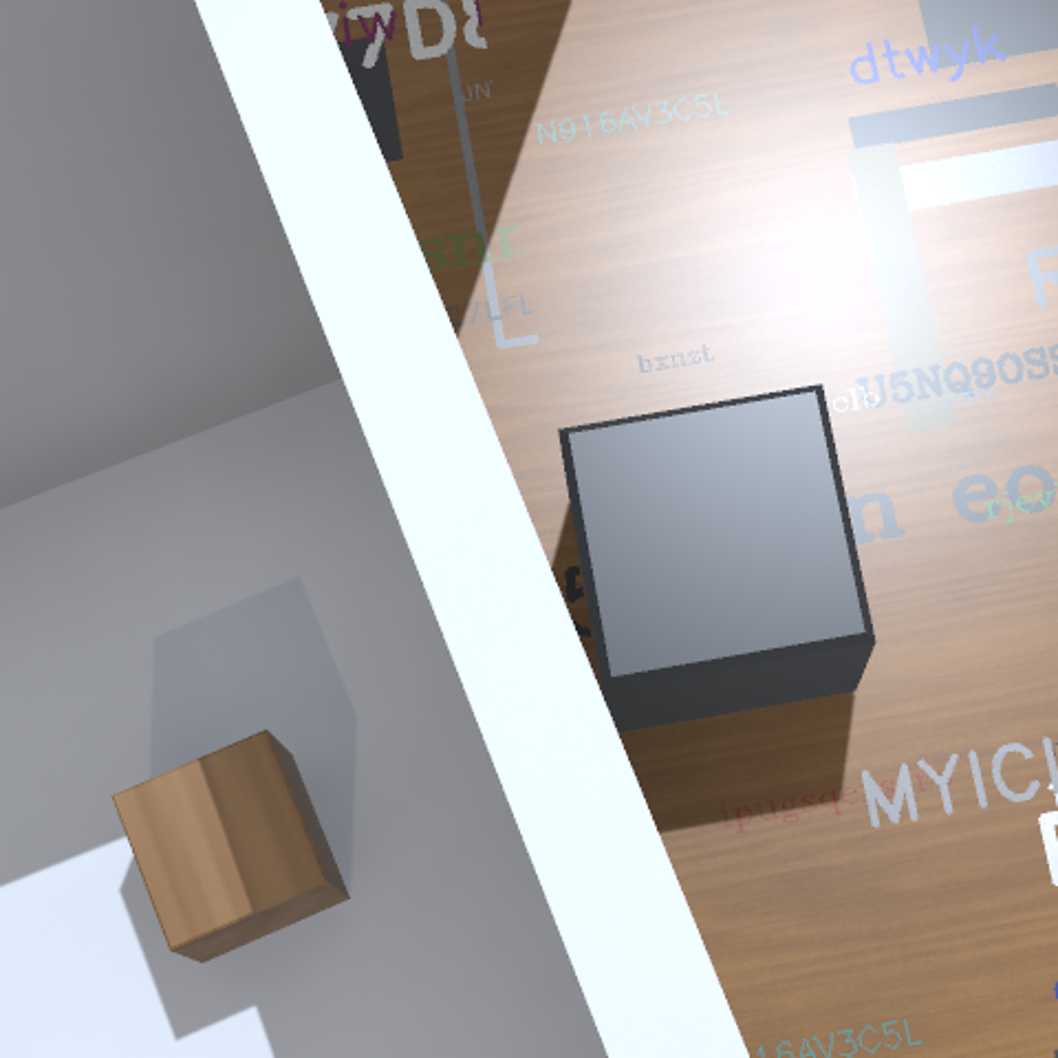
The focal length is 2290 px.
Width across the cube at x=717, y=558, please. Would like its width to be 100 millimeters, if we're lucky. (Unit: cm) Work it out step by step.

Distance ≈ 34.8 cm
Endpoints: (585, 581), (852, 534)
Size in the image = √((852 - 585)² + (581 - 534)²) = 271 px
True size = distance × size in the image / focal length = 34.8 × 271 / 2290 = 4.1 cm
